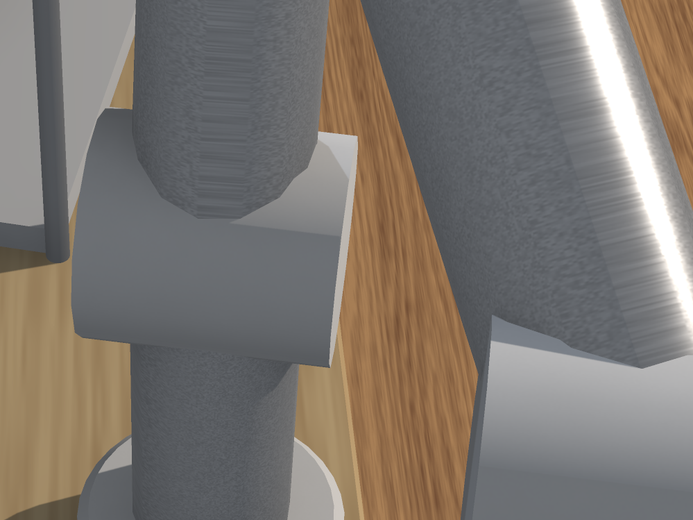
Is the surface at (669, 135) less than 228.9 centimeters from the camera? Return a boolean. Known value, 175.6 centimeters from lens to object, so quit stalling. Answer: True
